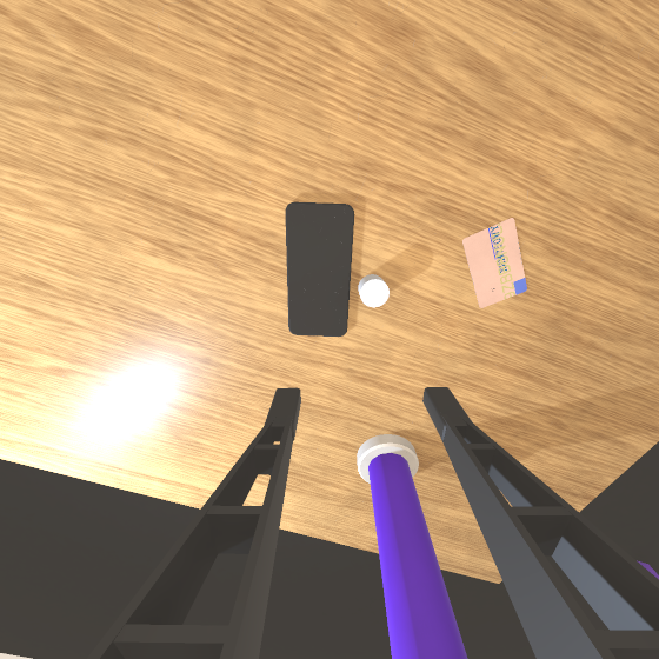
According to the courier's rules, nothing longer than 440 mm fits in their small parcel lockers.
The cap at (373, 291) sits 280 mm from the camera.
